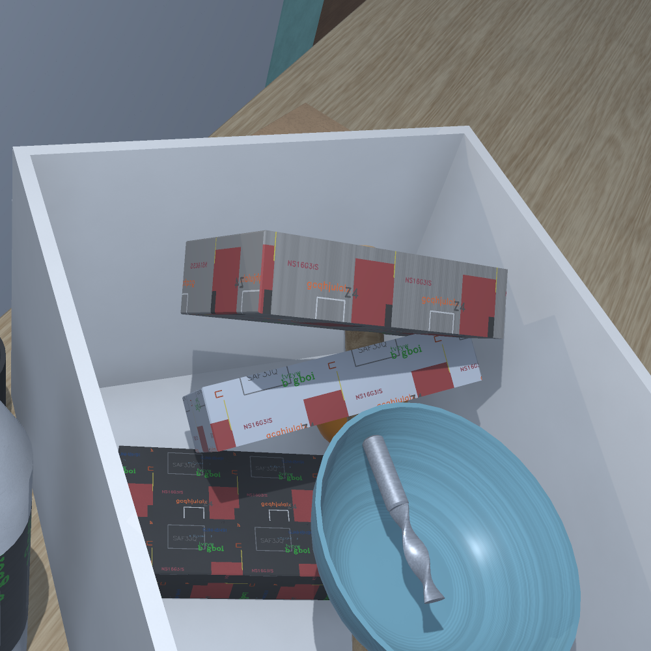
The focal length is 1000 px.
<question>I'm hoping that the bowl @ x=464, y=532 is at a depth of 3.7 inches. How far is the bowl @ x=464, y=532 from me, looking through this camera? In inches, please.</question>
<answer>23.3</answer>
